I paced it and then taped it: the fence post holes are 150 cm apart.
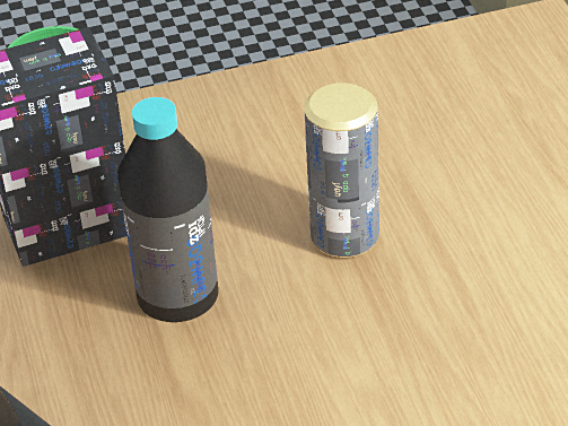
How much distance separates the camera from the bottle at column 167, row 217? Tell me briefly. The bottle at column 167, row 217 sits about 113.9 cm away.
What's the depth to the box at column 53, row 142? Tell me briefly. About 119.5 cm from the camera.
